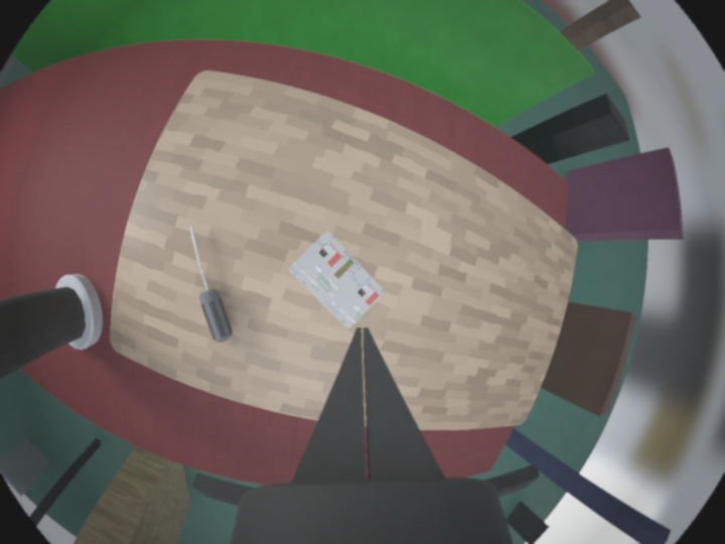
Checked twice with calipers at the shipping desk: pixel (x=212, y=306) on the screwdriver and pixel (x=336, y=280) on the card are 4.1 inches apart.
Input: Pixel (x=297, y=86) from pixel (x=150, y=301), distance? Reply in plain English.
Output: 9.5 inches
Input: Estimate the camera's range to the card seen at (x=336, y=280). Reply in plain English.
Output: 8.5 inches from the camera.
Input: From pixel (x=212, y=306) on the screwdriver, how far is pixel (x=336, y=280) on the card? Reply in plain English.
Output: That's given as 4.1 inches.
